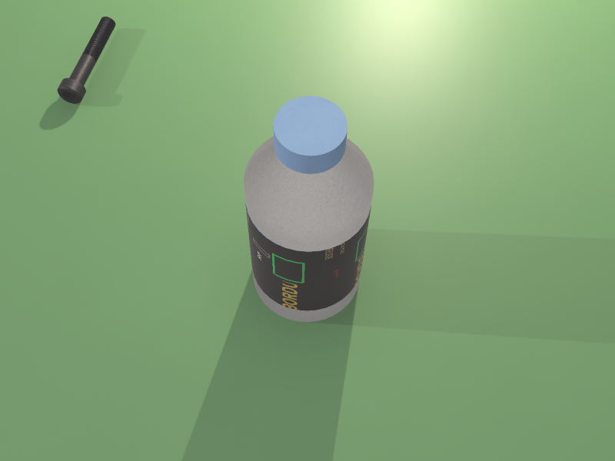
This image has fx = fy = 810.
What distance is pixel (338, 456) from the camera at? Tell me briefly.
The camera sees pixel (338, 456) at a depth of 395 mm.
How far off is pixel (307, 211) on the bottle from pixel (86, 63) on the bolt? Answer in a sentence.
The straight-line distance between pixel (86, 63) on the bolt and pixel (307, 211) on the bottle is 228 mm.
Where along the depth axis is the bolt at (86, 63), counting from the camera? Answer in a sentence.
The distance from the camera to the bolt at (86, 63) is 499 mm.
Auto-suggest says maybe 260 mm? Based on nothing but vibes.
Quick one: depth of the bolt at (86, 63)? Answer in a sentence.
The bolt at (86, 63) has a depth from the camera of 499 mm.
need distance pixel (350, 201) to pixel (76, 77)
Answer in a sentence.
In the real scene, pixel (350, 201) and pixel (76, 77) are separated by 230 mm, point to point.
